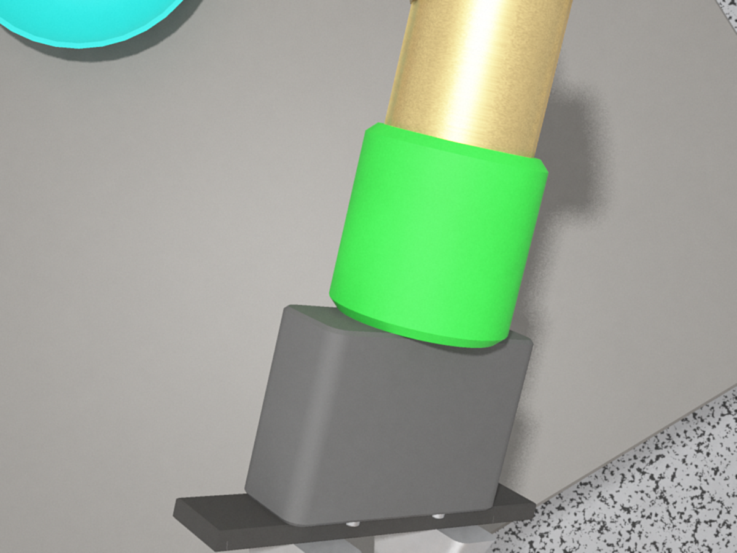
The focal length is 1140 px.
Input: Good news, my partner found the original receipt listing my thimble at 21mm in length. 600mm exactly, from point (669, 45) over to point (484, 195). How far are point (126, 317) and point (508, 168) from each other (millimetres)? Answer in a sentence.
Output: A string stretched from point (126, 317) to point (508, 168) would measure 580mm.
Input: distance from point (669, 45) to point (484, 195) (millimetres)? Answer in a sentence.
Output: As the crow flies, point (669, 45) to point (484, 195) is 600mm.
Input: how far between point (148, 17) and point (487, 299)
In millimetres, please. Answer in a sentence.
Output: A string stretched from point (148, 17) to point (487, 299) would measure 583mm.
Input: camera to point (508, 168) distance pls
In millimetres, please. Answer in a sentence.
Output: Along the camera's viewing axis, point (508, 168) is 414mm out.
